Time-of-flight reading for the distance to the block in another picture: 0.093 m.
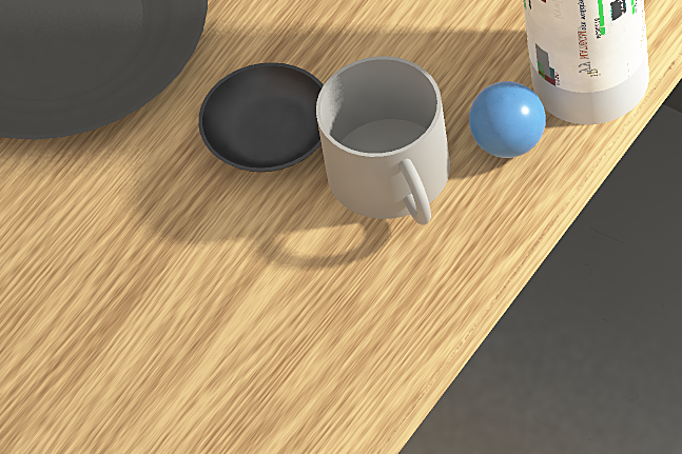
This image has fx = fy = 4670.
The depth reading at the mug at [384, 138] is 3.5 m.
